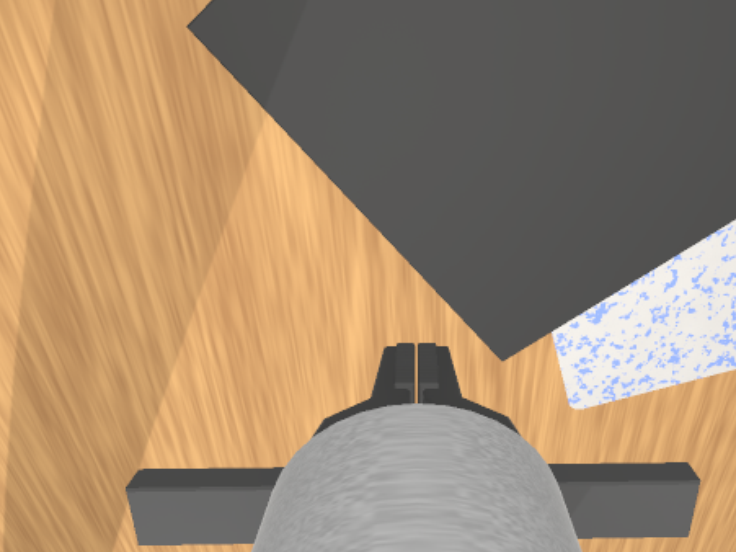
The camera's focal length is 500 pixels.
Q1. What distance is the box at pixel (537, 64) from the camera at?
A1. approximately 17.5 centimeters

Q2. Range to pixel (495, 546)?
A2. approximately 6.4 centimeters

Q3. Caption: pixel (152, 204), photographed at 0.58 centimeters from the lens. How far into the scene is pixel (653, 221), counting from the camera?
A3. approximately 20.5 centimeters

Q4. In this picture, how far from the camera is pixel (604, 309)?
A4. approximately 28.9 centimeters

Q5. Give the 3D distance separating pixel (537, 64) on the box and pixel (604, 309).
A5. approximately 17 centimeters

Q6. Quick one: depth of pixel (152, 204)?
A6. That 0.58 centimeters doesn't fit this picture. I'd estimate 27 centimeters.

